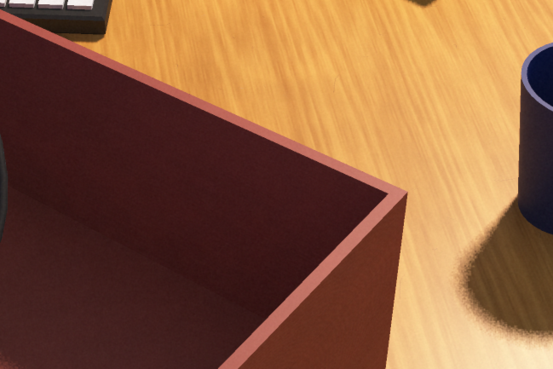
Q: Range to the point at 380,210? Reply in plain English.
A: 58.9 centimeters, roughly.
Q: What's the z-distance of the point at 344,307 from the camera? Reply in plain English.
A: Its depth is about 59 centimeters.
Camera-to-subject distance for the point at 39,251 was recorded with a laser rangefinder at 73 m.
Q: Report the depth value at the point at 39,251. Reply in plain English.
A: 73 m can't be right. It looks like about 73.2 centimeters.
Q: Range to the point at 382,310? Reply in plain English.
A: The point at 382,310 sits about 63.4 centimeters away.
